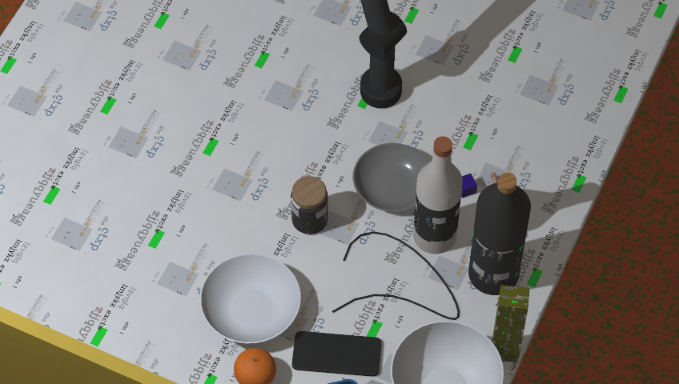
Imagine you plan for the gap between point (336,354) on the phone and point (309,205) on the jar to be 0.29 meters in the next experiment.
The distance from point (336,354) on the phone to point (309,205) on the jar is 0.26 meters.
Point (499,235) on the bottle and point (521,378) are 0.87 meters apart.
